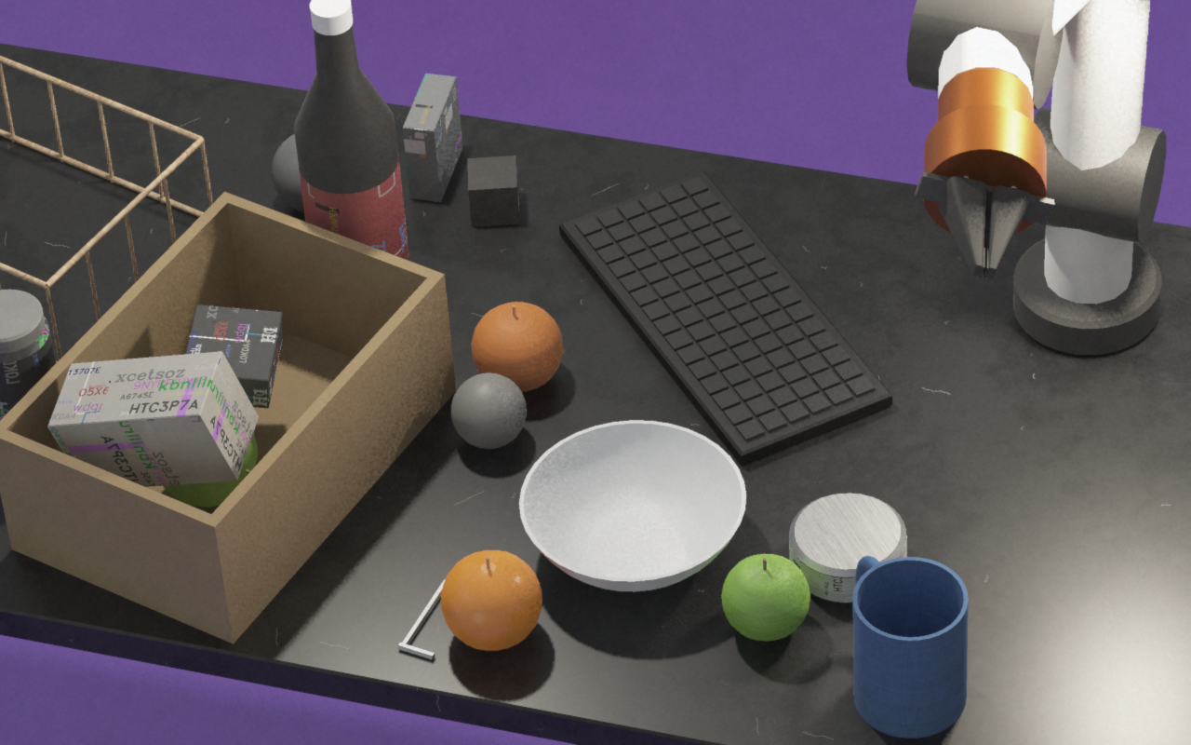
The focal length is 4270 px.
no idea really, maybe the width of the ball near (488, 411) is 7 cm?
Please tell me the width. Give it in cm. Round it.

6 cm, roughly.

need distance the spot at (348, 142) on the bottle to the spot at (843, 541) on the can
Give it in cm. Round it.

Estimated: 48 cm.

